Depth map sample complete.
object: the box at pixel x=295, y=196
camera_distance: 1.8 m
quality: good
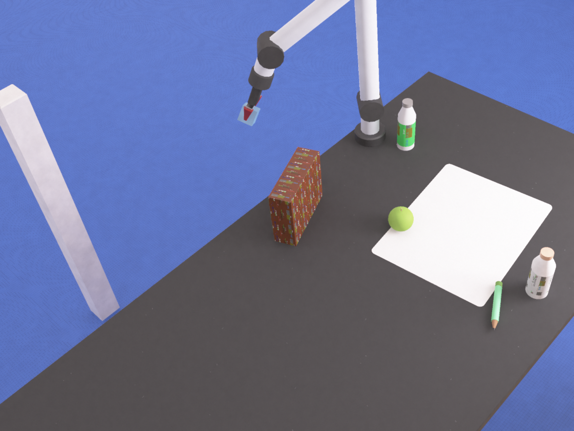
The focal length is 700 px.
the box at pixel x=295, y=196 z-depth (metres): 1.8
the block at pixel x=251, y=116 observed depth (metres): 2.1
